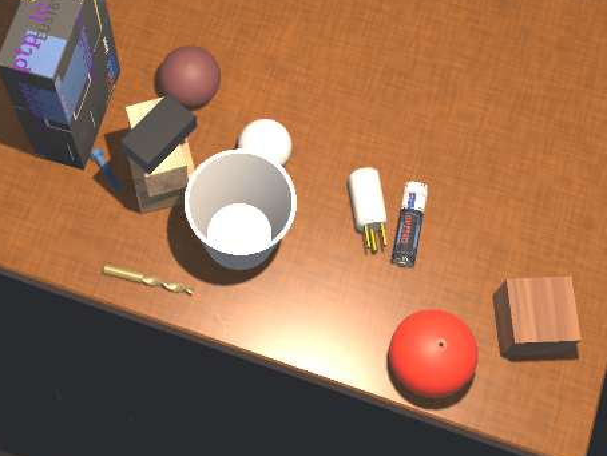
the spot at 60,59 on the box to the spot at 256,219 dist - 8.7 in
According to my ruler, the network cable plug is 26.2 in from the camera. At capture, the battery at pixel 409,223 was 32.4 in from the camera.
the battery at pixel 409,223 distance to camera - 32.4 in
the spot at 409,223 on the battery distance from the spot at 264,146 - 4.7 in
